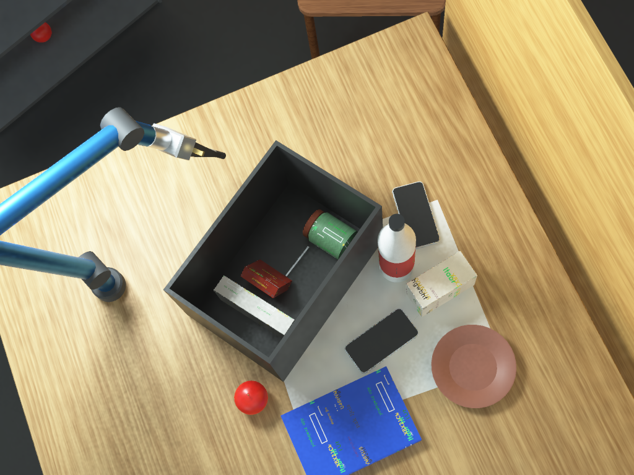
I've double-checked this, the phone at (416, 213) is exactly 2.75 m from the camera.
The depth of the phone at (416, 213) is 2.75 m.
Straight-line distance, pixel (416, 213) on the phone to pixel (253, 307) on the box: 0.57 m.
